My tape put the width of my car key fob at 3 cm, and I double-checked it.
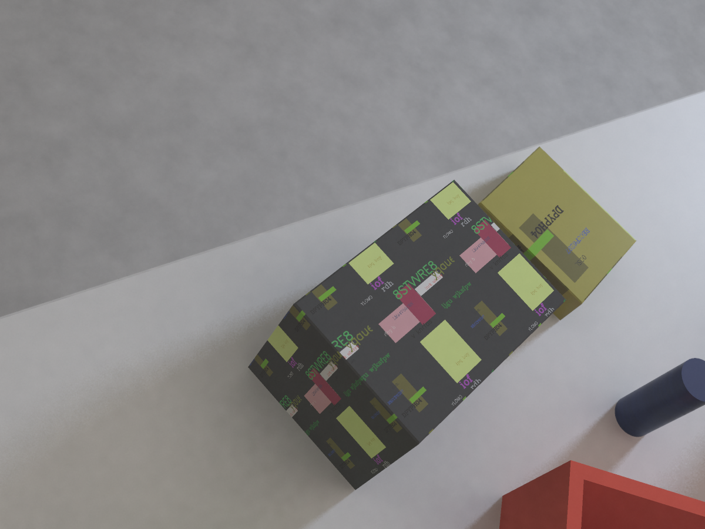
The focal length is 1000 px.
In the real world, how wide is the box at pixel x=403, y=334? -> 8.8 cm
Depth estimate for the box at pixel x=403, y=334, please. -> 49.4 cm
